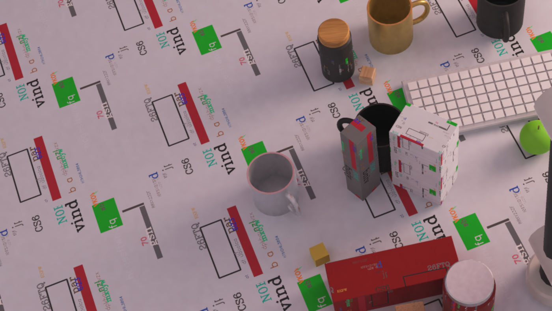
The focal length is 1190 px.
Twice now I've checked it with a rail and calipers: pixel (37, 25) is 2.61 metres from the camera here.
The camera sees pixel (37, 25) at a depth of 2.61 metres.
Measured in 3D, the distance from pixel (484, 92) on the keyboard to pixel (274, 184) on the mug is 0.46 metres.
